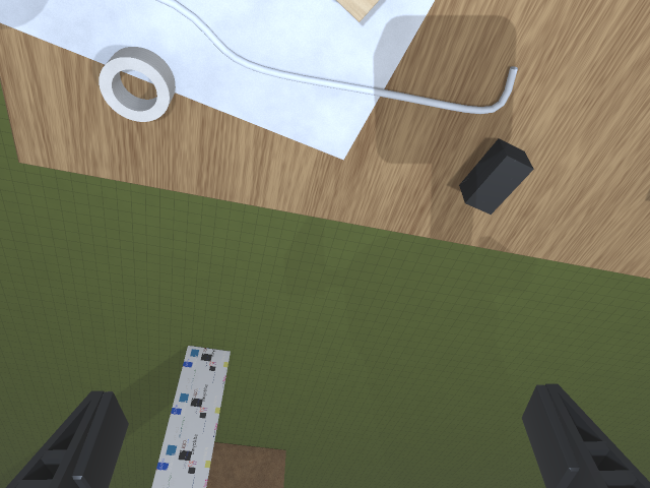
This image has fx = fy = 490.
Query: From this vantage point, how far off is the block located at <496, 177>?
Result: 39.7 cm
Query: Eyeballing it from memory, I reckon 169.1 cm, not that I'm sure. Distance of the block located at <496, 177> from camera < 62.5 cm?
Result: Yes
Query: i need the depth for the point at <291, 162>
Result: 41.9 cm
